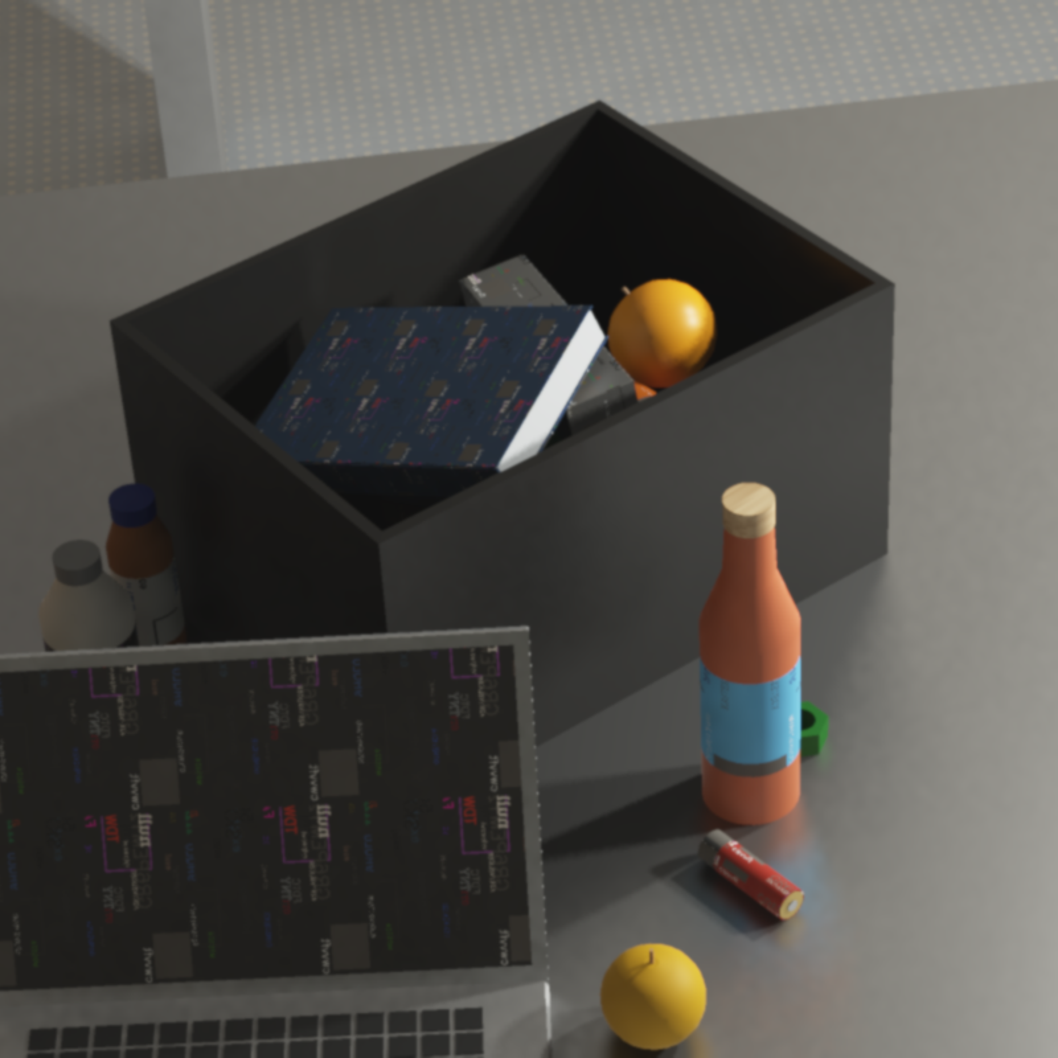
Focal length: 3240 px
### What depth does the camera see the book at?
2.04 m

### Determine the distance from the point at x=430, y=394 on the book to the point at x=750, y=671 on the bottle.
0.28 m

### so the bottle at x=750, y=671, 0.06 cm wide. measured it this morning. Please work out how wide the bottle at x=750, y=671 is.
I think there's been a mix-up: it looks like 0.06 m, not 0.06 cm.

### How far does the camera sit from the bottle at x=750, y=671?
1.91 m

